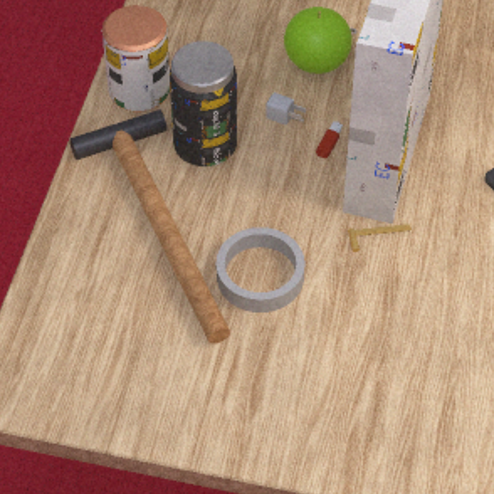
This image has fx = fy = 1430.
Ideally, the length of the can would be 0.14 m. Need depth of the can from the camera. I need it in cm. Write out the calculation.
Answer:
Physical size ≈ 12.3 cm
Endpoints: (133, 5), (139, 109)
Size in the image = √((139 − 133)² + (109 − 5)²) = 104 px
Depth = focal length × physical size / size in the image = 1430 × 12.3 / 104 = 169.1 cm
